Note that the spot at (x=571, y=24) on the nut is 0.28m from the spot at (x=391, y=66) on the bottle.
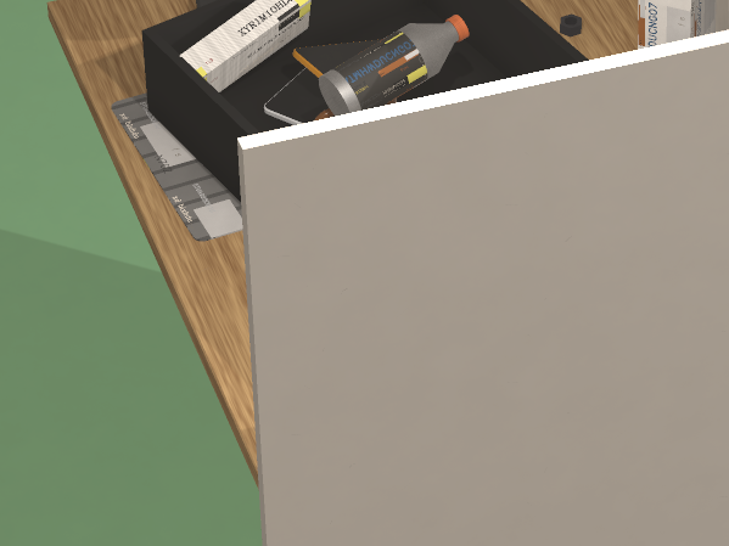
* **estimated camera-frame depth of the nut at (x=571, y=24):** 3.88m
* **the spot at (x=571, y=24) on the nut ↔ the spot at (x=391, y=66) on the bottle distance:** 0.28m
